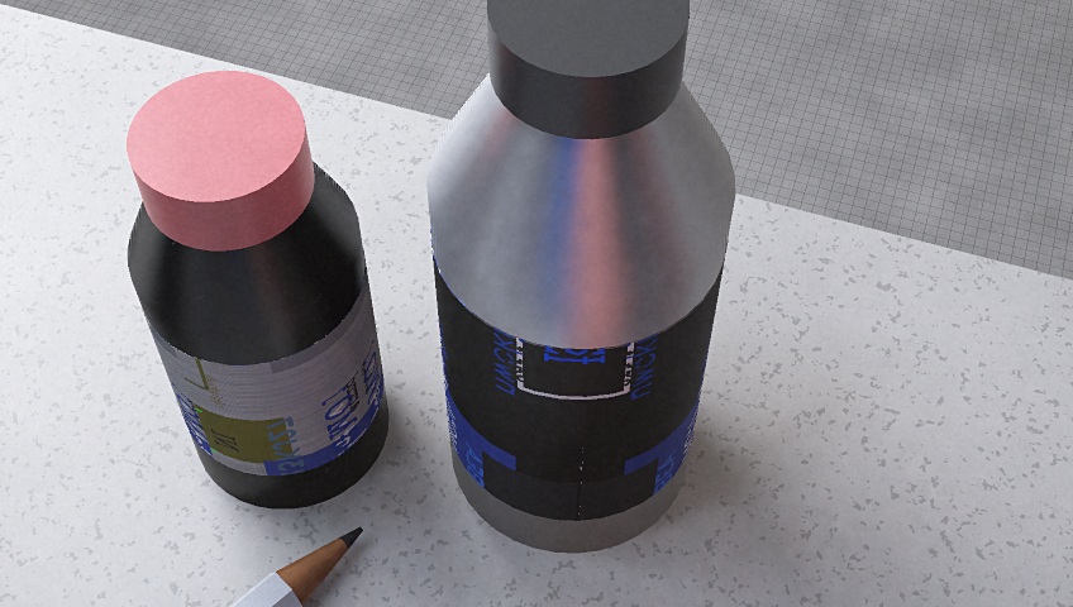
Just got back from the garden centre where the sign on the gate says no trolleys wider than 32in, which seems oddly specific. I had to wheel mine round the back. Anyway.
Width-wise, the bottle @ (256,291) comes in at 1.6in.
